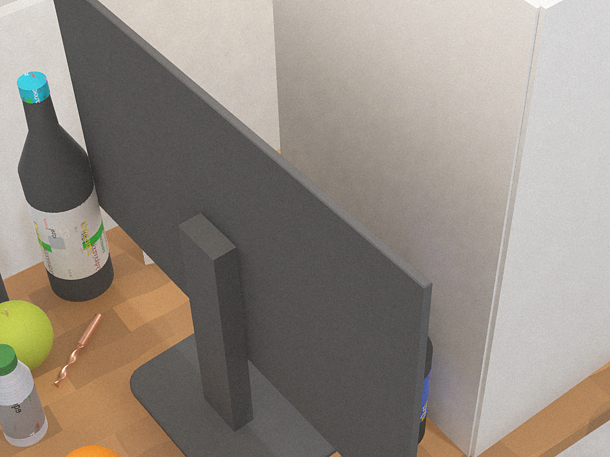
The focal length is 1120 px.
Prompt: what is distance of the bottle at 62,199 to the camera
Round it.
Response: 119cm

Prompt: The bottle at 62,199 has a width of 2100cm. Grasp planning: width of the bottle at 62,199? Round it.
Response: 2100cm can't be right. It looks like about 7cm.

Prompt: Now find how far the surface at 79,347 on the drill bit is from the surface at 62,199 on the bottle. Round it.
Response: 18cm

